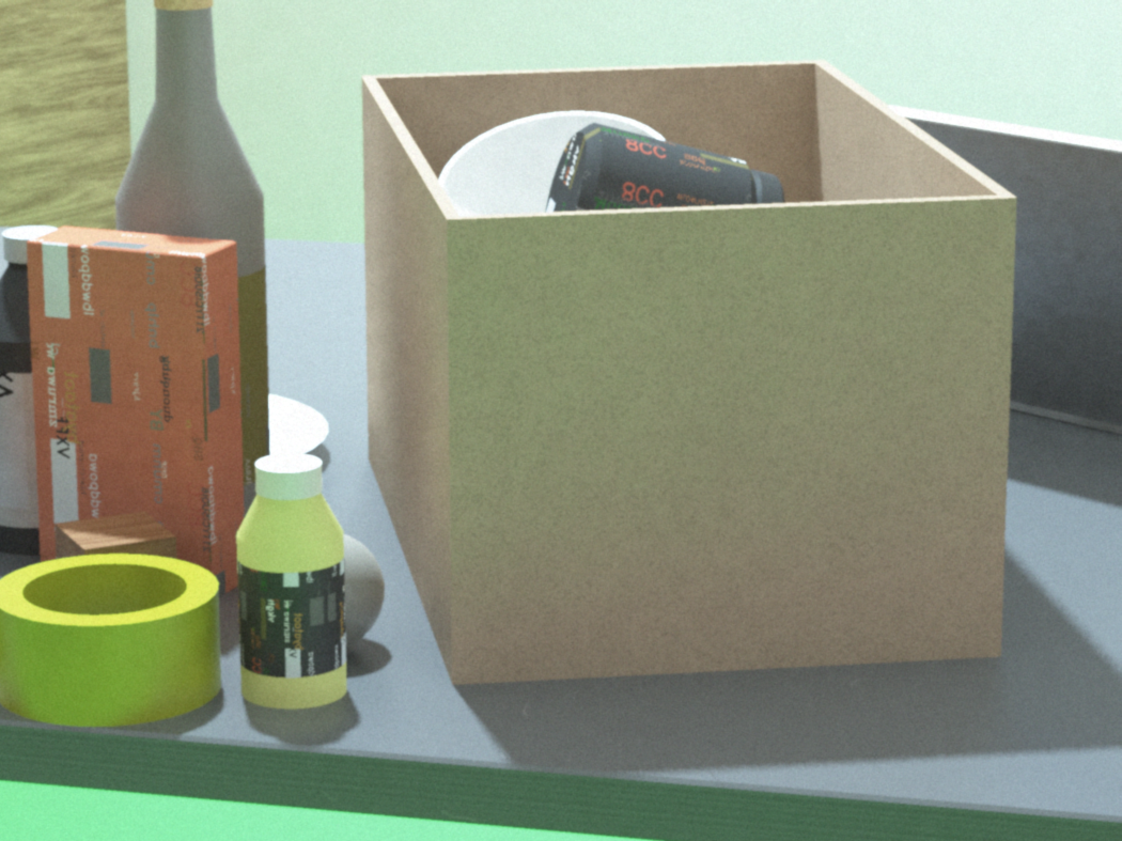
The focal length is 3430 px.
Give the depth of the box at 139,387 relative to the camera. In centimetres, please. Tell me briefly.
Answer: The box at 139,387 is at a depth of 170cm.
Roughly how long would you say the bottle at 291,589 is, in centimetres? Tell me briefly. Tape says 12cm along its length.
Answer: The longest visible dimension of the bottle at 291,589 is 12cm.
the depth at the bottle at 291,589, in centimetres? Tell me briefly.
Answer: The bottle at 291,589 has a depth from the camera of 161cm.
